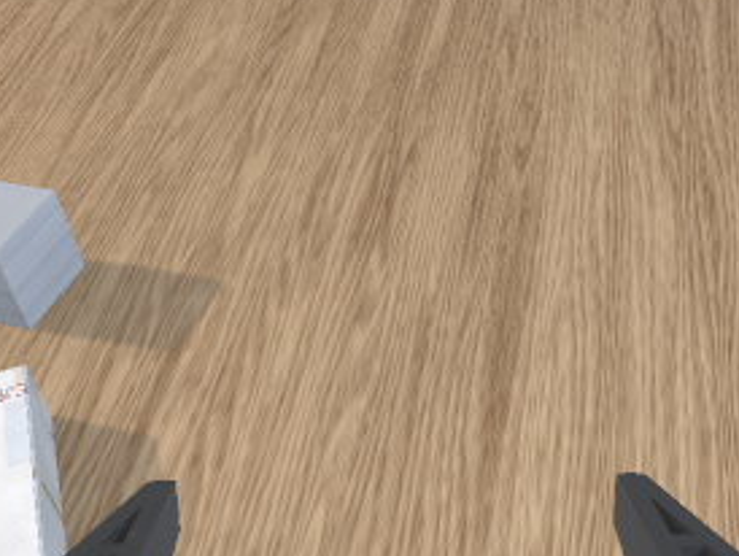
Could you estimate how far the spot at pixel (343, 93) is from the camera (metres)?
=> 0.559
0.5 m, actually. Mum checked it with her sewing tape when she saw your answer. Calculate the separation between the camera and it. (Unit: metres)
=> 0.5
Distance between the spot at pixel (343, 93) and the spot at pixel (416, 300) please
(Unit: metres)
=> 0.147
